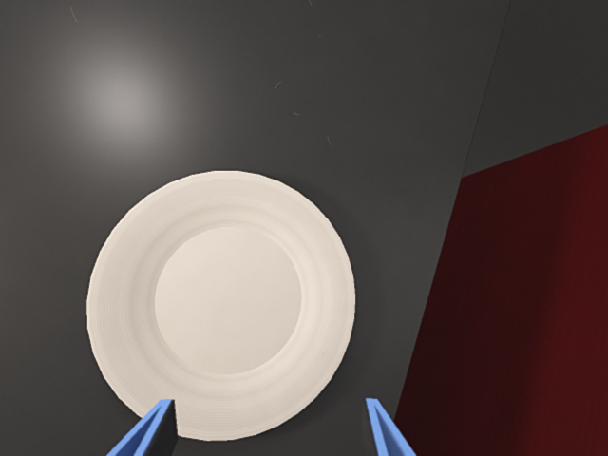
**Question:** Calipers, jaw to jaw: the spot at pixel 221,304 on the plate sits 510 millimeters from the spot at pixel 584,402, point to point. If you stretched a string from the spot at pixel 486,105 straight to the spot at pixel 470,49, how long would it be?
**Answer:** around 1078 millimeters

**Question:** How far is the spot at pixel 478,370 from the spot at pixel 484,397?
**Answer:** around 49 millimeters

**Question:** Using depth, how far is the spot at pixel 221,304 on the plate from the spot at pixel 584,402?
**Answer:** 510 millimeters

